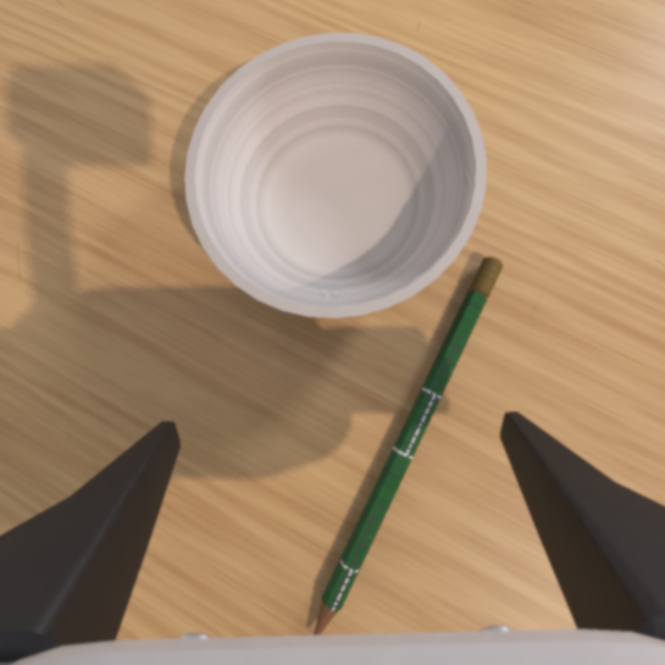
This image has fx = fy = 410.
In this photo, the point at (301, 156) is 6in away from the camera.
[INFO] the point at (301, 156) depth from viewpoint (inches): 6
